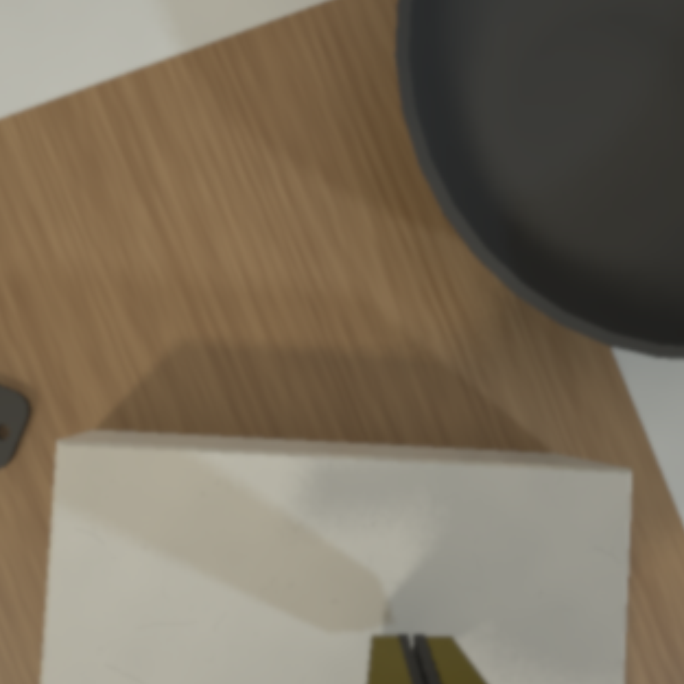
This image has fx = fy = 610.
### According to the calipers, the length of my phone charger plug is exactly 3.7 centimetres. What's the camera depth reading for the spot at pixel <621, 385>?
17.6 centimetres.

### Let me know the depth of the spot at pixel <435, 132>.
15.4 centimetres.

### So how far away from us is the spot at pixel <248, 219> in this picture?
16.1 centimetres.

